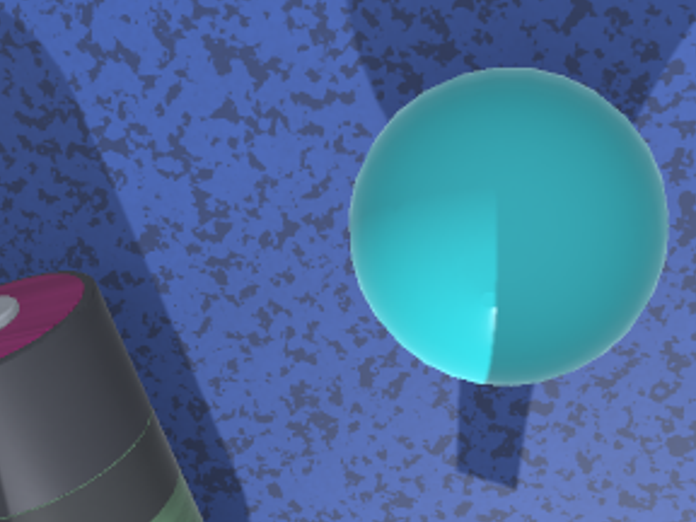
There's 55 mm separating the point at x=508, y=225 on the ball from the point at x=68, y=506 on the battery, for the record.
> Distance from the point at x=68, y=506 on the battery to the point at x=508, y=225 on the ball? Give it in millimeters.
55 mm
